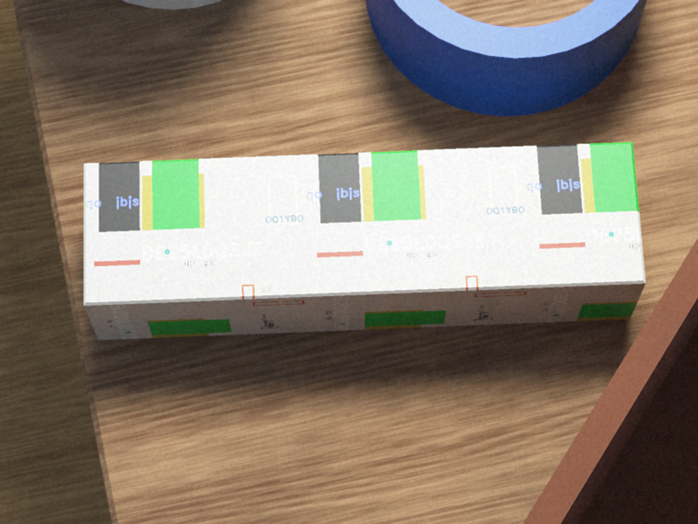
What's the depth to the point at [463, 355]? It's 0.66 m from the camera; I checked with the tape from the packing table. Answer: That's 0.66 m.
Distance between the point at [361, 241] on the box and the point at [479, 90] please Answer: I get 0.074 m.
